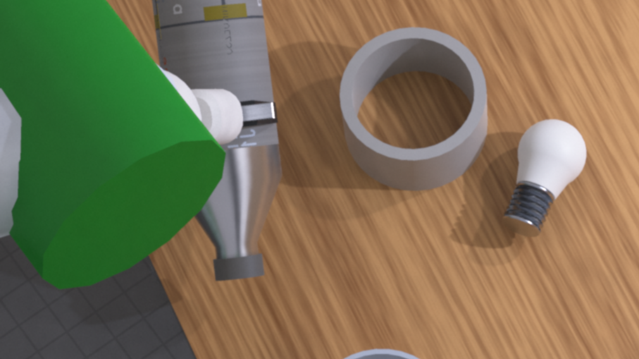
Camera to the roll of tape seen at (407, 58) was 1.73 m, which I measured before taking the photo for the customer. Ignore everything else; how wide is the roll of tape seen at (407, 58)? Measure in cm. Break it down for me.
Depth = 173.0 cm (from the question)
Endpoints: (342, 116), (486, 101)
Size in pixels = sqrt((486 - 342)^2 + (116 - 101)^2) = 145 px
Focal length ≈ 2790 px
Actual size = depth * size in pixels / focal length = 173.0 * 145 / 2790 = 9.0 cm
